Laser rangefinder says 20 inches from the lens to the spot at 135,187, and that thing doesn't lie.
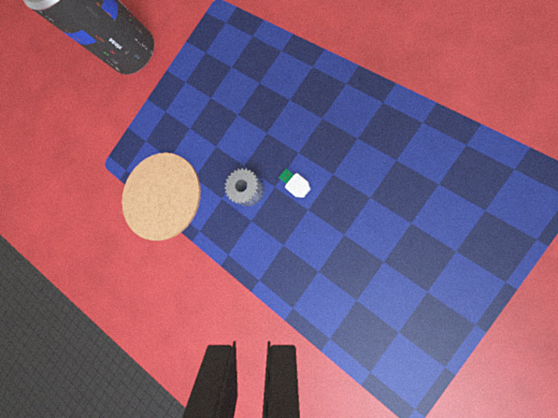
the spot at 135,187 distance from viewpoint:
20 inches
